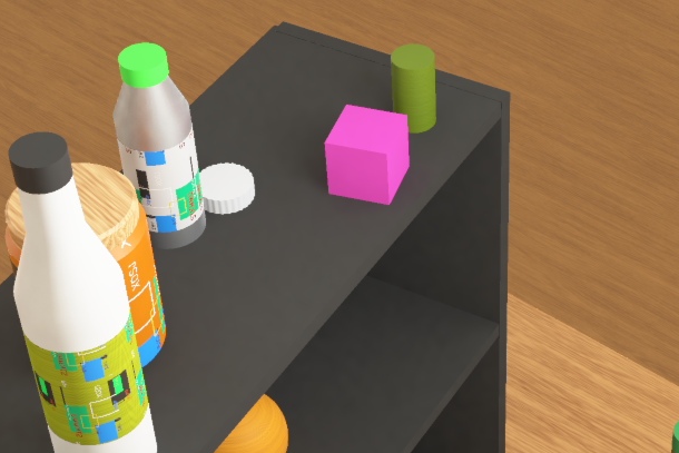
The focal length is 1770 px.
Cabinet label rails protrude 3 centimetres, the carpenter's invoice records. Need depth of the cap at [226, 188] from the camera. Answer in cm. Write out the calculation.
Physical size ≈ 3.6 cm
Edge pixels: (201, 191), (253, 184)
Size in the image = √((253 − 201)² + (191 − 184)²) = 52 px
Depth = focal length × physical size / size in the image = 1770 × 3.6 / 52 = 122.5 cm
